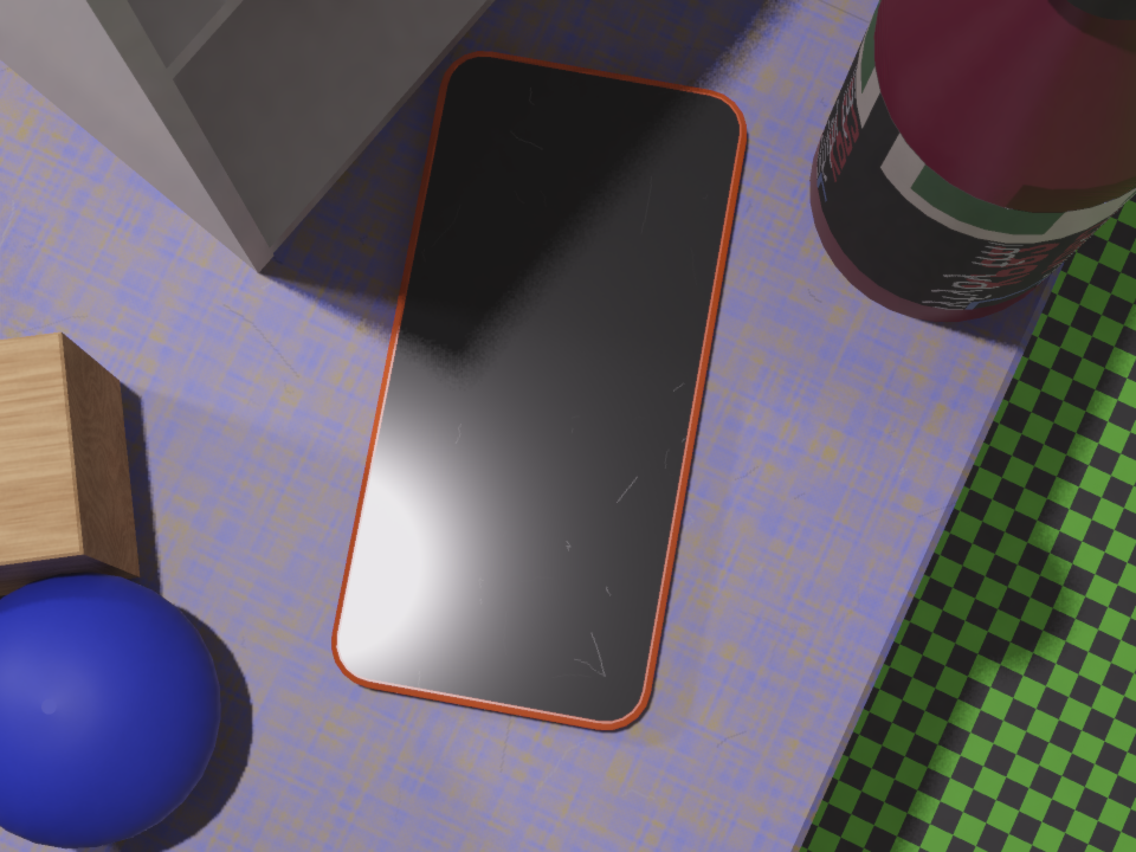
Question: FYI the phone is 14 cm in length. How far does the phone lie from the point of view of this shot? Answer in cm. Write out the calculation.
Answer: True span = 14.0 cm (given)
Endpoints: (483, 707), (599, 69)
Apparent span = √((599 - 483)² + (707 - 69)²) = 648 px
Focal length ≈ 2070 px
Depth = focal length · true span / apparent span = 2070 · 14.0 / 648 = 44.7 cm
